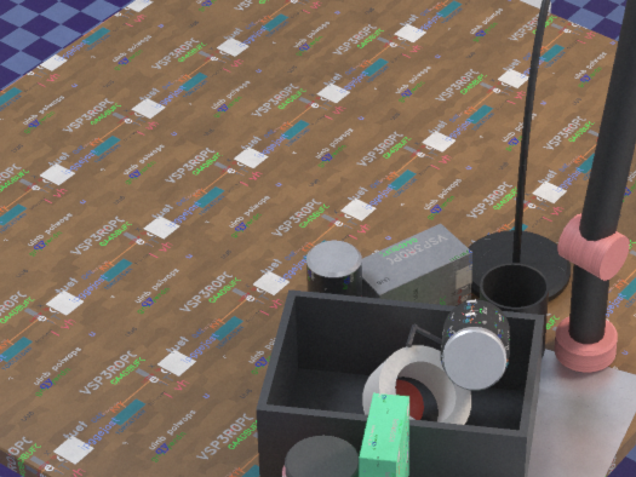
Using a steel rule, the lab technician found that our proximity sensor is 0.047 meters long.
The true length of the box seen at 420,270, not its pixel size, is 0.13 meters.
